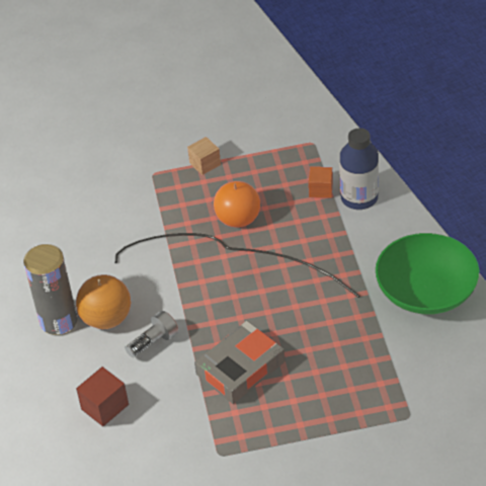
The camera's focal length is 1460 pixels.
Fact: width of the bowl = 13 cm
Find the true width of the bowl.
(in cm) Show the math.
Real size = 13.0 cm (your figure)
No estimate is needed, so the answer is 13.0 cm.
